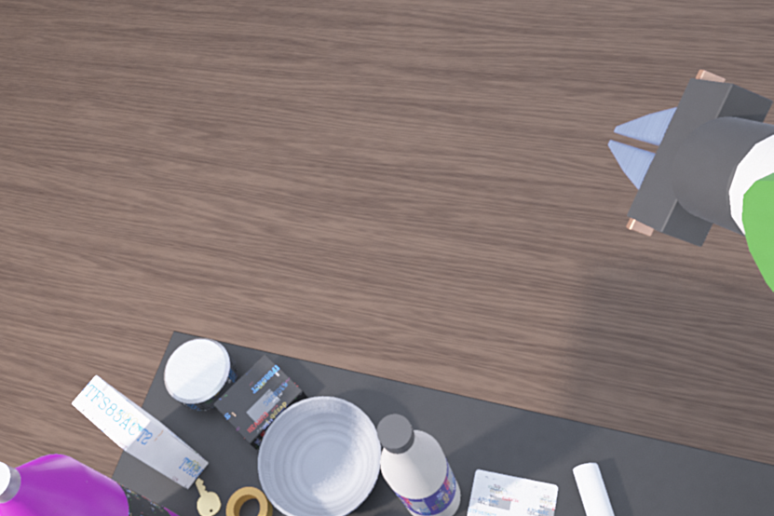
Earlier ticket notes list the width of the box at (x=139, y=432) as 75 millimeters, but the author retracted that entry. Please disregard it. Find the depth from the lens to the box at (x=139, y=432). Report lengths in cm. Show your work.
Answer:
Real size: about 4.2 cm
Opposite edges: (126, 451), (152, 417)
Apparent size = sqrt((152 - 126)^2 + (451 - 417)^2) = 43 px
Focal length: about 820 px
Distance = focal length * real size / apparent size = 820 * 4.2 / 43 = 80.1 cm
